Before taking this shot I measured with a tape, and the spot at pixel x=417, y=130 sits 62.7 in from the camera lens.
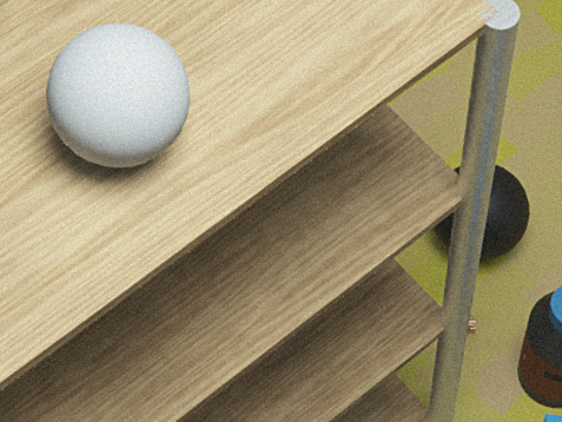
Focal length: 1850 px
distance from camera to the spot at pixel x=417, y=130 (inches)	62.7
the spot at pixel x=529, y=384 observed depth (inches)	57.4
